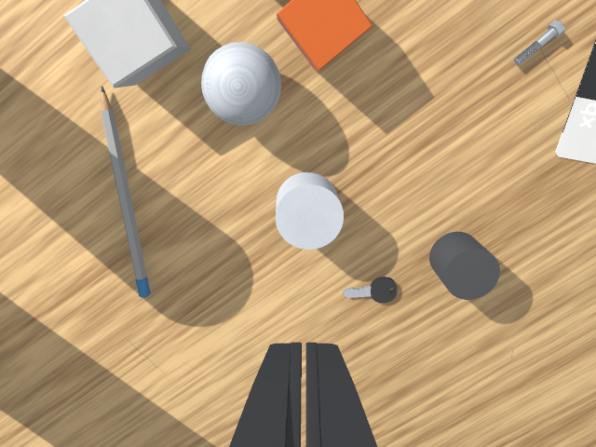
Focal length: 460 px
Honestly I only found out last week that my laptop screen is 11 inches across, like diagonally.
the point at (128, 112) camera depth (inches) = 10.7
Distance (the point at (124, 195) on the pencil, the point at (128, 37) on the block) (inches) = 3.8
